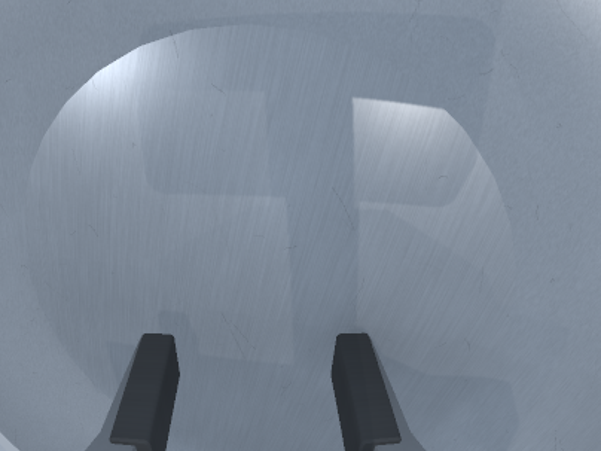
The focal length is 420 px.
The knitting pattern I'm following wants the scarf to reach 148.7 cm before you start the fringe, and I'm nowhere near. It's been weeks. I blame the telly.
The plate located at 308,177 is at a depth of 8.5 cm.
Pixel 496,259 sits 8.7 cm from the camera.
